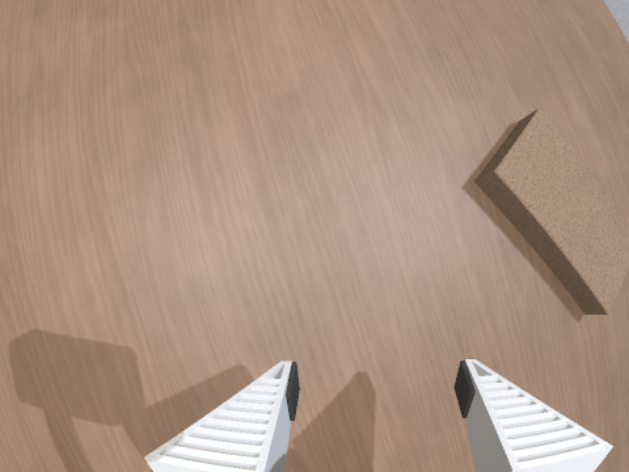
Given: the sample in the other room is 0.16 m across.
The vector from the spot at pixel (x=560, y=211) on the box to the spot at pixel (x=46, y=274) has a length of 0.29 m.
